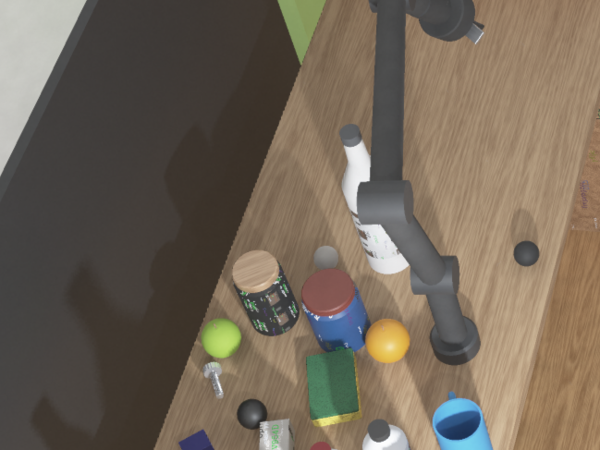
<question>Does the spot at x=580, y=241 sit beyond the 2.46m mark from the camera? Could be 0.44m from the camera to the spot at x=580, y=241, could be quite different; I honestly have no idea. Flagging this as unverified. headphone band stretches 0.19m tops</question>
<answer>Yes.</answer>
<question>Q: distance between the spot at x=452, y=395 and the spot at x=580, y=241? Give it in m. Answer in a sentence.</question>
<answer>It comes to 1.21m.</answer>
